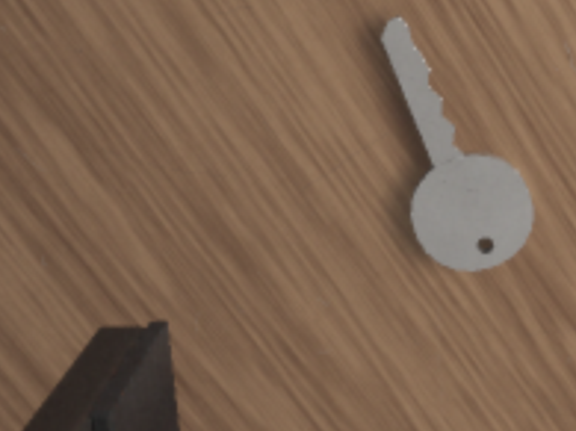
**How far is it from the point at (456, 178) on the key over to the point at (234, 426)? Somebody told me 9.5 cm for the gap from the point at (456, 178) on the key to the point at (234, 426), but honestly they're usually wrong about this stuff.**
Somewhere around 8.2 cm.

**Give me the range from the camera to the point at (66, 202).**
Its depth is about 24.1 cm.

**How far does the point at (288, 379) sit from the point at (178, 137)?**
approx 6.4 cm

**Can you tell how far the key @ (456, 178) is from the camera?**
I'd estimate 22.4 cm.

